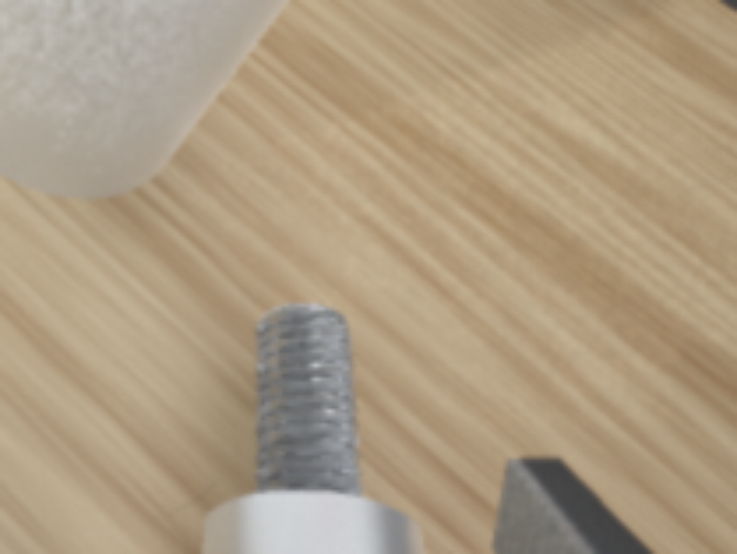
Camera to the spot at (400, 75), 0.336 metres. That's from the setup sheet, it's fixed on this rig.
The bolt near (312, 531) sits 0.172 metres from the camera.
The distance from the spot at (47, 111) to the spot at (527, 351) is 0.158 metres.
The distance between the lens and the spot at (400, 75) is 0.336 metres.
